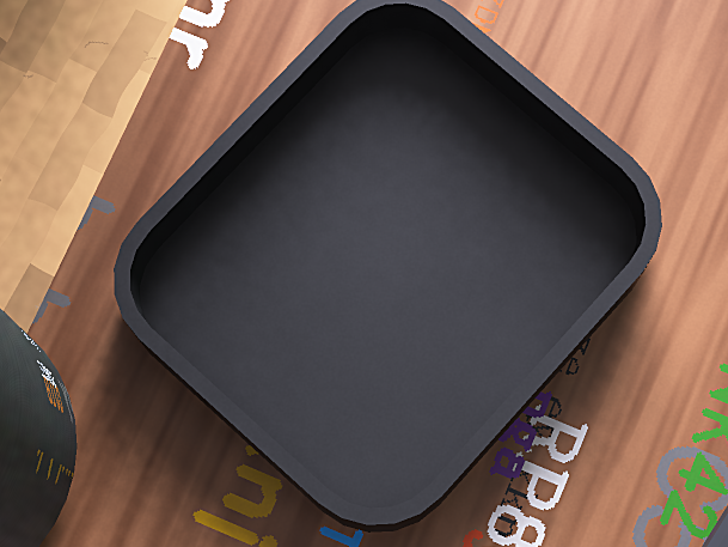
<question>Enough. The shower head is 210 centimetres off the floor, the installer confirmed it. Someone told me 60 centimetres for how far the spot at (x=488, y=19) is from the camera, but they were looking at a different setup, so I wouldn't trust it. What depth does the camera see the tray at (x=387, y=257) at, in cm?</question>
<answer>43.3 centimetres</answer>
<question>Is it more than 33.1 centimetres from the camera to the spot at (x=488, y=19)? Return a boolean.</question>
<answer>true</answer>
